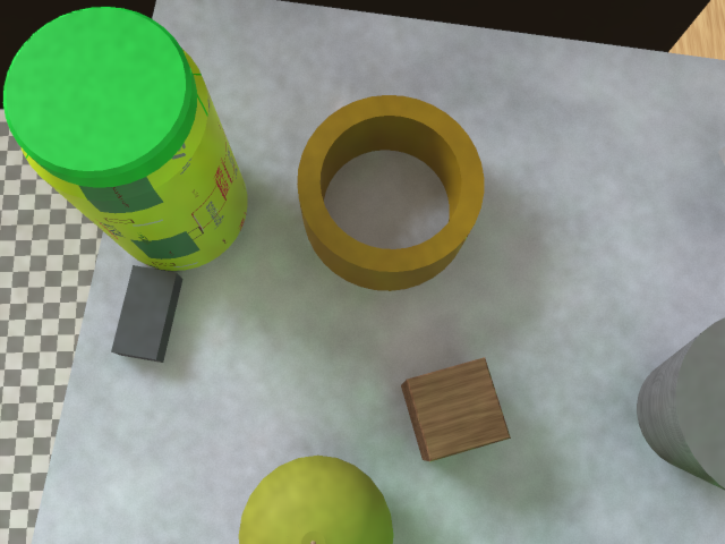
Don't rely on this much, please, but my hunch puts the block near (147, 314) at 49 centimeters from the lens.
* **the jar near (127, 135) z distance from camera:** 28.3 centimeters
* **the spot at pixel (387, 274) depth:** 38.4 centimeters
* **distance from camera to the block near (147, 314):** 40.2 centimeters
